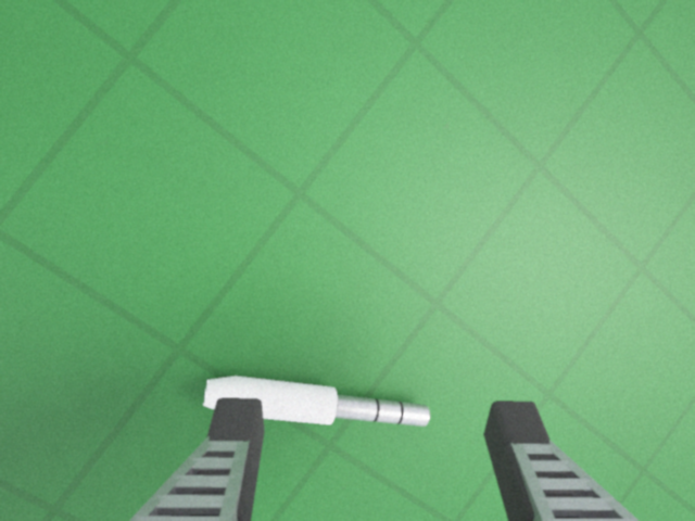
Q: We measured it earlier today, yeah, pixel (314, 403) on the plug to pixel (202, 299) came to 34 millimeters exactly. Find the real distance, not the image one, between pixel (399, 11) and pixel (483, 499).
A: 126 millimeters
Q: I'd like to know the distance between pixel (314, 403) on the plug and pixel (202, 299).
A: 34 millimeters
